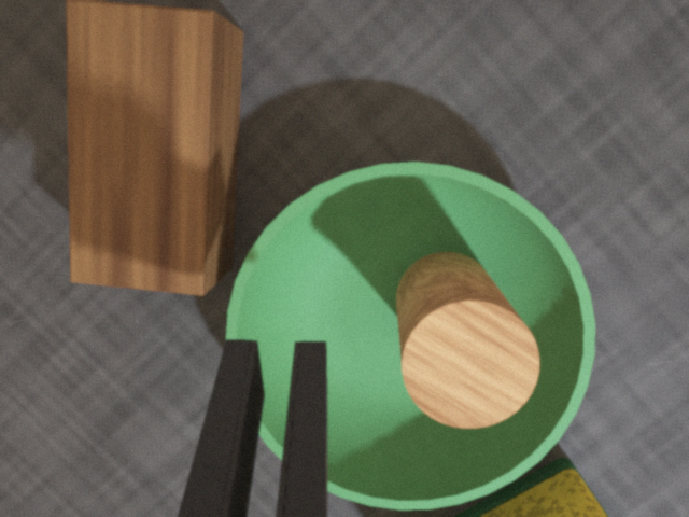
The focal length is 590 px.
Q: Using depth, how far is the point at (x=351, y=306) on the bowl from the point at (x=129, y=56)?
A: 95 millimetres
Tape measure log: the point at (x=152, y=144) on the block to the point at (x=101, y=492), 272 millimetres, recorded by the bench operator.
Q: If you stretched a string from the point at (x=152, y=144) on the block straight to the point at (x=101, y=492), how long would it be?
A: 272 millimetres
